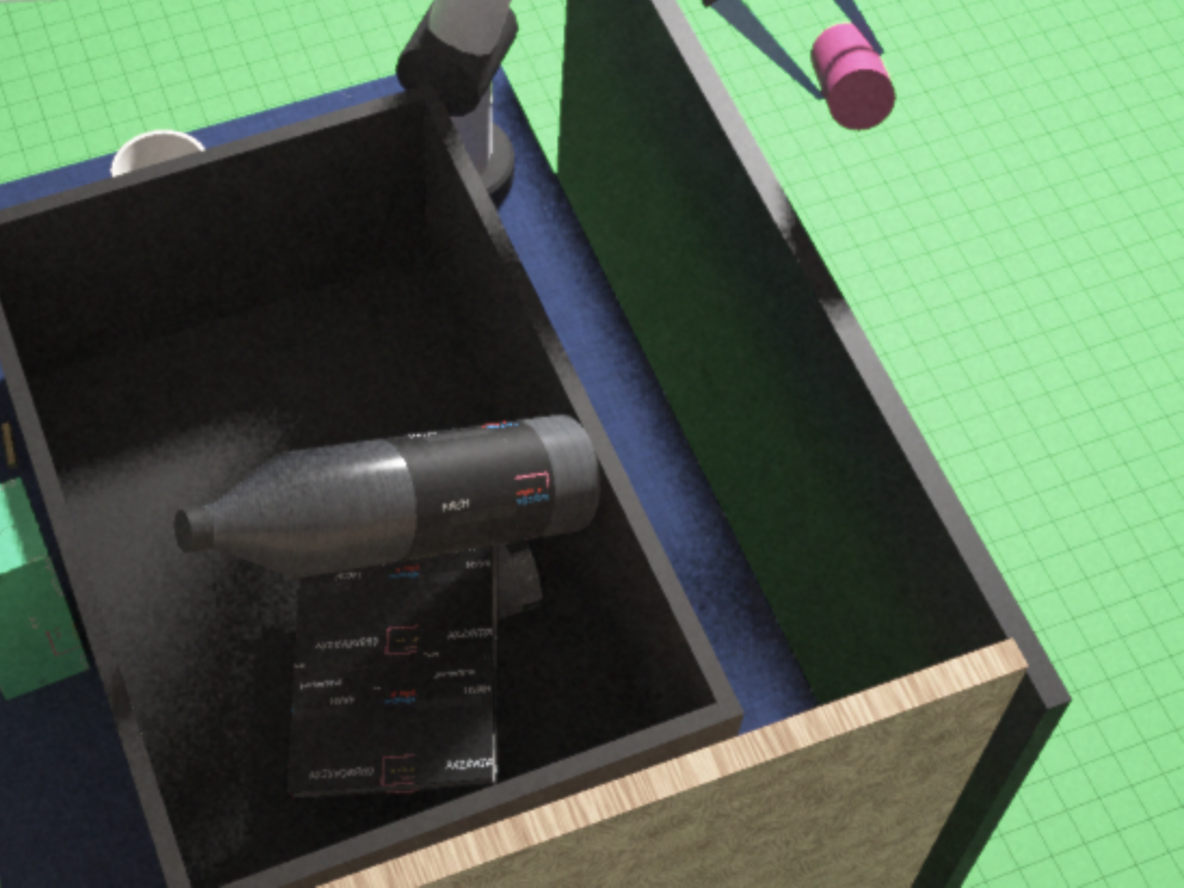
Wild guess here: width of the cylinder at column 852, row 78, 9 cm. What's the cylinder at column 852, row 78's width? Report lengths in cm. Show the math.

Distance from the camera ≈ 158.8 cm
Edges: (822, 90), (883, 63)
Span in the image = sqrt((883 - 822)^2 + (90 - 63)^2) = 67 px
Focal length ≈ 2100 px
Real span = distance from the camera * span in the image / focal length = 158.8 * 67 / 2100 = 5.1 cm
